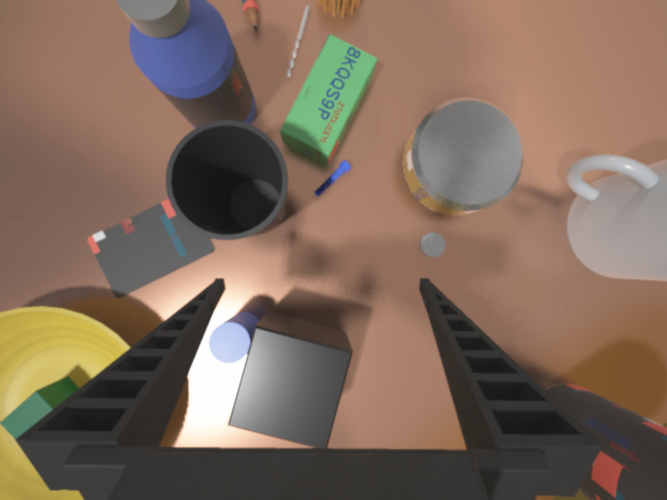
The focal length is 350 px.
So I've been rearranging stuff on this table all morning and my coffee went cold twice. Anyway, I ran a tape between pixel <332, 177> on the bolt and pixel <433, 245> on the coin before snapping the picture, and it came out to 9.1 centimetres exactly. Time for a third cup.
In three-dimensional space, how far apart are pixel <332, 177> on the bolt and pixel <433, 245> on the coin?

9.1 centimetres.

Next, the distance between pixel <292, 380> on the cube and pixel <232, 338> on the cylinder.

4.7 centimetres.

